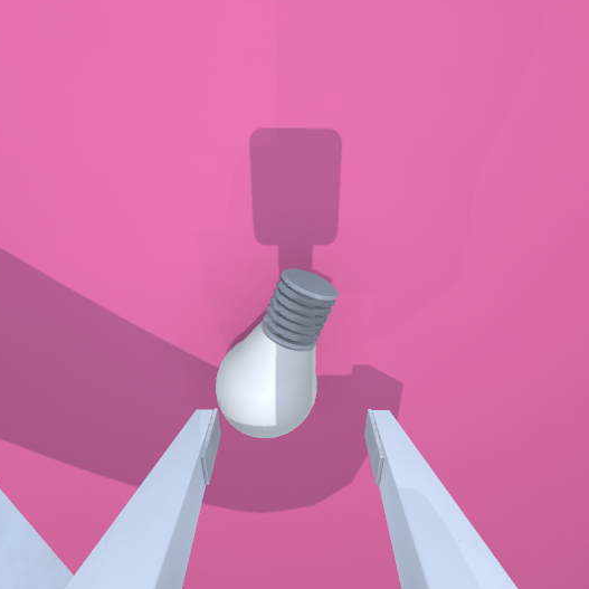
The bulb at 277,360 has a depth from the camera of 14.1 cm.
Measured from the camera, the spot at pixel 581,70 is 13.8 cm away.
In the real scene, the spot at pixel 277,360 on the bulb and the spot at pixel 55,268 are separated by 11 cm, point to point.
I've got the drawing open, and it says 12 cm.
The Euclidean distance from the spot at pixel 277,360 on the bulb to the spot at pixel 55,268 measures 12 cm.
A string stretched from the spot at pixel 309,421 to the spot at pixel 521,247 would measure 15.9 cm.
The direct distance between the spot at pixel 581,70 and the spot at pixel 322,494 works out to 28.5 cm.
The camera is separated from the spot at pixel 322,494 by 25.4 cm.
